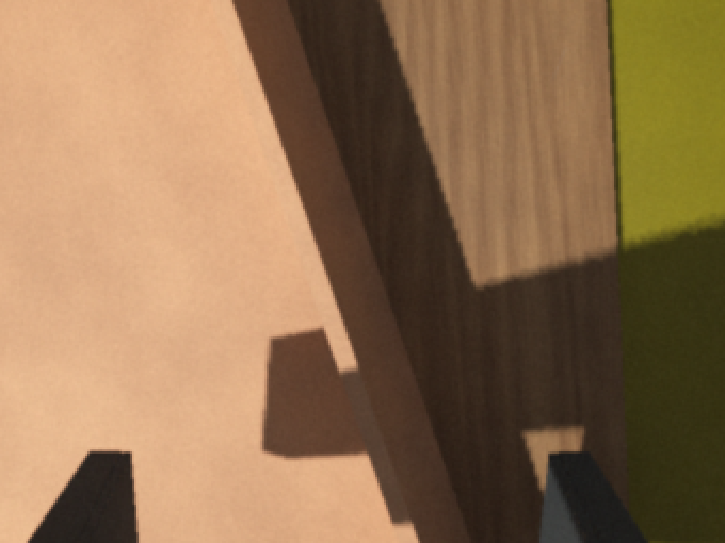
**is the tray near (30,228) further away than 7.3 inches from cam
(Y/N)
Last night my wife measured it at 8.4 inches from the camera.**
Y

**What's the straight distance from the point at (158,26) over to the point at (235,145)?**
1.4 inches

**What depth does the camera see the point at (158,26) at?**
7.3 inches

